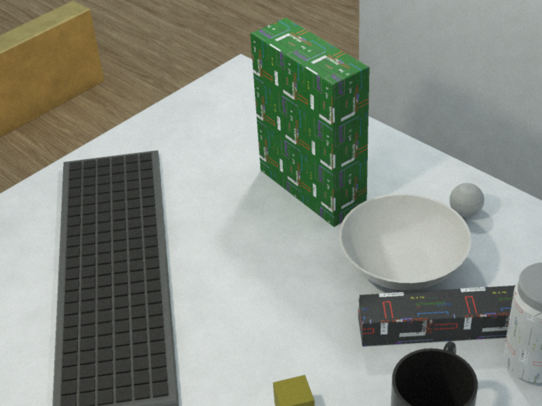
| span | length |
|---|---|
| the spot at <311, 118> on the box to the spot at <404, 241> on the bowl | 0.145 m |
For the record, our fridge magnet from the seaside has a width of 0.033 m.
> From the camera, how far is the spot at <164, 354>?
0.779 m.
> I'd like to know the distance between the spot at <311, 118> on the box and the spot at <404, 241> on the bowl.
0.145 m.
